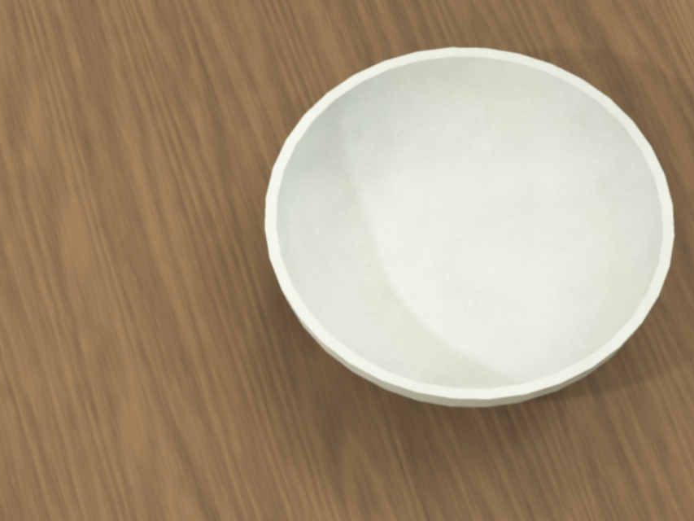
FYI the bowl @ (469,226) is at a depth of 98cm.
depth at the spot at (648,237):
95cm
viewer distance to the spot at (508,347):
96cm
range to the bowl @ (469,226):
98cm
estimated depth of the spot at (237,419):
95cm
